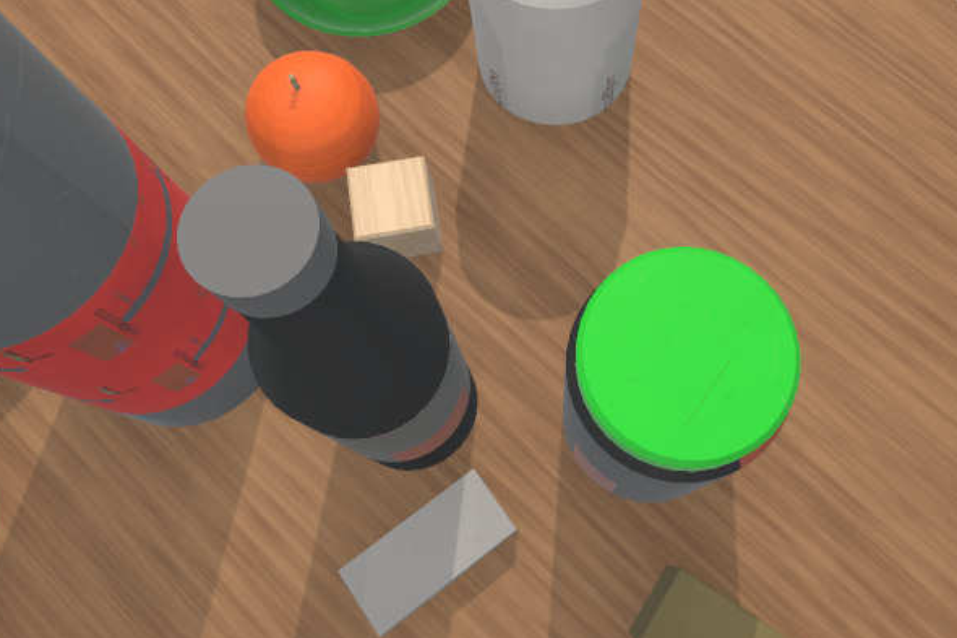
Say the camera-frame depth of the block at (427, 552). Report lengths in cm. 37.3 centimetres
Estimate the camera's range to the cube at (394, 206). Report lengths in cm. 40.2 centimetres
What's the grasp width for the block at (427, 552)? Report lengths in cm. 3.1 centimetres
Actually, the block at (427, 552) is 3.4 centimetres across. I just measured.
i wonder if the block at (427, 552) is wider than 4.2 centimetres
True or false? False
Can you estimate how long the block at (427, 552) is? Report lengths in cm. 7.4 centimetres
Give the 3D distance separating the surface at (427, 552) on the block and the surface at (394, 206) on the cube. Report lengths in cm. 16.2 centimetres
